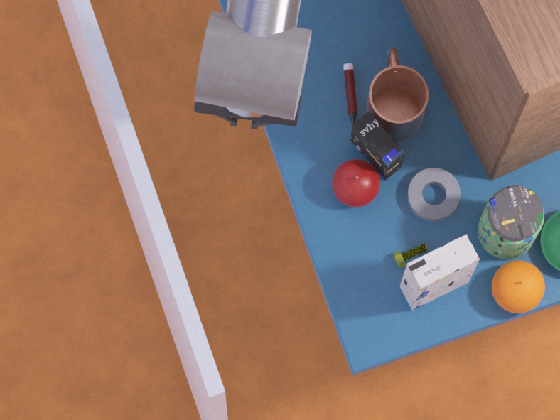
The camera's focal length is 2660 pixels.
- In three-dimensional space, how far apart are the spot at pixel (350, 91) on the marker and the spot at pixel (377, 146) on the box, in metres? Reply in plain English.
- About 0.13 meters.
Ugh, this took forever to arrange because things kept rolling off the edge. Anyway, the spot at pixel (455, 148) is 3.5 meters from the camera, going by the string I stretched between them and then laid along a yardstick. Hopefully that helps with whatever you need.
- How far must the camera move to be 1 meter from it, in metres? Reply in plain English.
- It works out to 2.5 meters.
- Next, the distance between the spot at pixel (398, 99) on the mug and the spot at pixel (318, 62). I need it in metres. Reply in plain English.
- I get 0.12 meters.
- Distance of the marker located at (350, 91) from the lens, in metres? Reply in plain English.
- Depth: 3.5 meters.
